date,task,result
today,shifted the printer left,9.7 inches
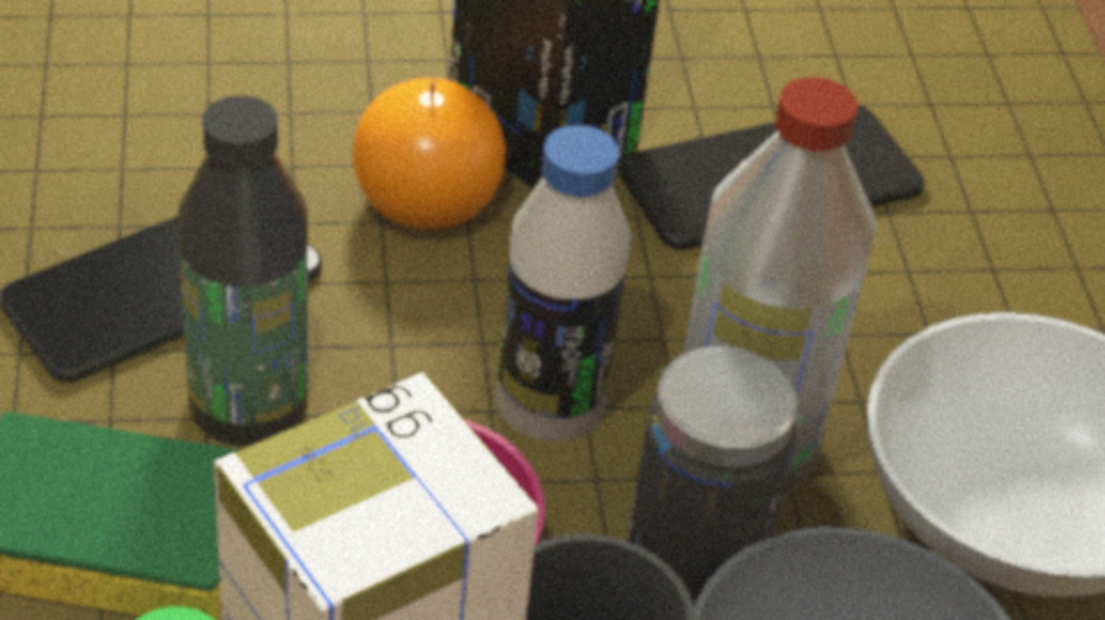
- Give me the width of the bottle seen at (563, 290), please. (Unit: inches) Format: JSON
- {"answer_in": 1.9}
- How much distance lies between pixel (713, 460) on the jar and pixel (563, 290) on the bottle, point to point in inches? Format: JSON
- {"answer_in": 4.1}
